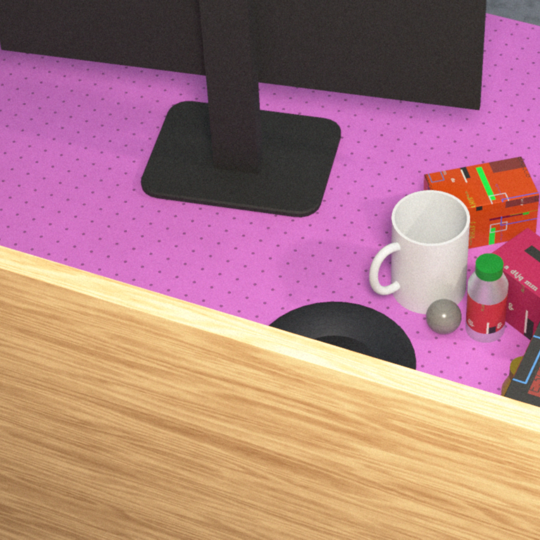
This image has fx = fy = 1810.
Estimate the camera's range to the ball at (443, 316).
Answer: 1.97 meters
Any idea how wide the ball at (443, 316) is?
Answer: 0.04 meters
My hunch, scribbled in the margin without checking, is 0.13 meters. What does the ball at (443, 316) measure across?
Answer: 0.04 meters
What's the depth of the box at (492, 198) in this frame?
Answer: 2.05 meters
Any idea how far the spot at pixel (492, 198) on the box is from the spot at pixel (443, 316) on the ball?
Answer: 0.16 meters
